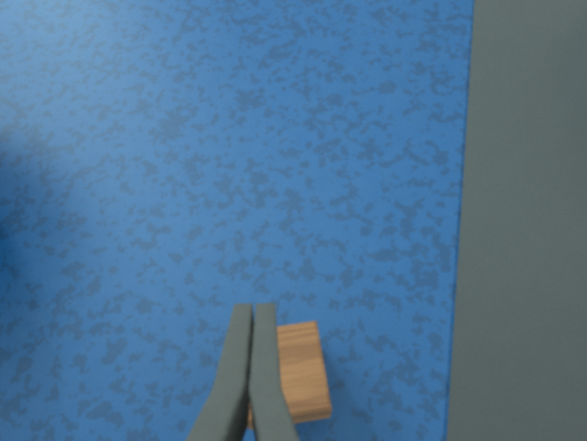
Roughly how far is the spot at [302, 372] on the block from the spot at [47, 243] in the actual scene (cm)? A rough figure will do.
Just about 15 cm.
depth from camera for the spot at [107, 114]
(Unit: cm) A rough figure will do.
Somewhere near 26 cm.
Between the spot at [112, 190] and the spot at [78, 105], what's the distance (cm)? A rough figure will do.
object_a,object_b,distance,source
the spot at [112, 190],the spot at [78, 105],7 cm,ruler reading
According to the information above, 7 cm.
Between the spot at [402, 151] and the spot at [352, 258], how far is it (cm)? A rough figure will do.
It comes to 7 cm.
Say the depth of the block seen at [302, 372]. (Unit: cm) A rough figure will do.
It's 15 cm away.
